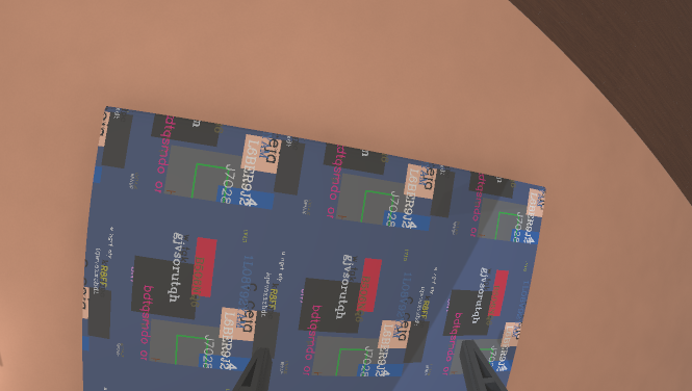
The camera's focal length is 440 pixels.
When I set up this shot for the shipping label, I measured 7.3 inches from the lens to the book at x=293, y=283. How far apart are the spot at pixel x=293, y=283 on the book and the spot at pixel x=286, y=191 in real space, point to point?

1.6 inches.

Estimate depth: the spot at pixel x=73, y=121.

6.5 inches.

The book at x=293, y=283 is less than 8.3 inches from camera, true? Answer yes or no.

Yes.

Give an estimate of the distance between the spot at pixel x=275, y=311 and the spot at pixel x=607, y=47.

65.2 inches.

